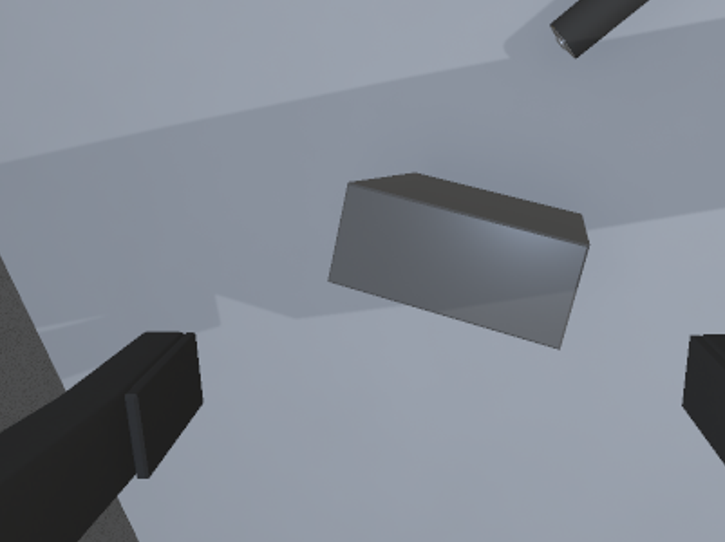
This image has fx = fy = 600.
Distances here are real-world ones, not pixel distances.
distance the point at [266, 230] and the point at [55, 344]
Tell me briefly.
Around 15.3 centimetres, point to point.
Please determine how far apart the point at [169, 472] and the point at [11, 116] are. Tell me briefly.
It comes to 21.7 centimetres.
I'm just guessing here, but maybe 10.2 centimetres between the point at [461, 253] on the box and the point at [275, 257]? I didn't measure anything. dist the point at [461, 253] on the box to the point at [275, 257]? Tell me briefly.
That's roughly 14.7 centimetres.
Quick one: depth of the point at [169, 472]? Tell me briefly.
Estimated at 36.1 centimetres.
